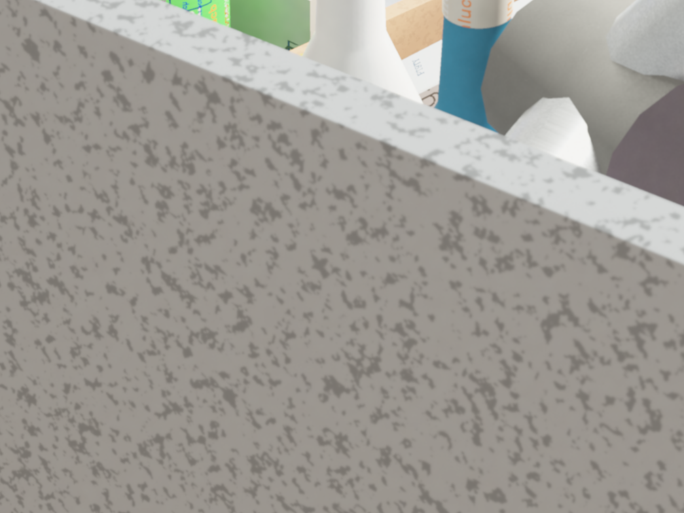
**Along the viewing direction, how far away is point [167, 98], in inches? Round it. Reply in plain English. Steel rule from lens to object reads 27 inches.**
Using the given value, 27 inches.

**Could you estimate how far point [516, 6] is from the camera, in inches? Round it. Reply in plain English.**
That's 53 inches.

